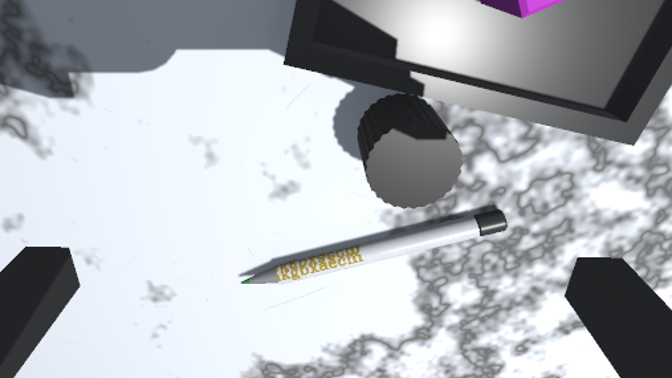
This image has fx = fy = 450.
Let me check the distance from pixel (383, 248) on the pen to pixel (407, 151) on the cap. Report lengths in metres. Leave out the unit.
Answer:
0.06
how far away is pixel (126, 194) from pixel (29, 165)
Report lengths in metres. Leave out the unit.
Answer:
0.039
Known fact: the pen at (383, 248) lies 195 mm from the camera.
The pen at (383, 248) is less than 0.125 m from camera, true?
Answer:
nope
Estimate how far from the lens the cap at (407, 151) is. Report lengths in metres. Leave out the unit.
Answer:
0.148
